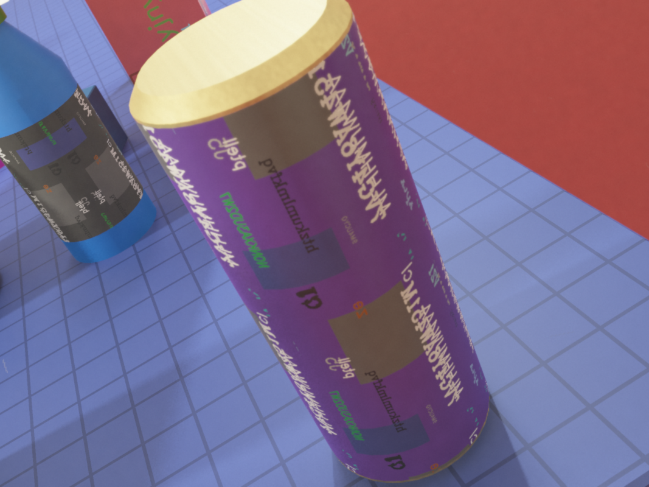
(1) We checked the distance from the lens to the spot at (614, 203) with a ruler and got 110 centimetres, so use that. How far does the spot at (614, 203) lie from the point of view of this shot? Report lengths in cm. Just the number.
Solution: 110
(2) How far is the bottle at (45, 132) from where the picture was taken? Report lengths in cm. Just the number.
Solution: 26
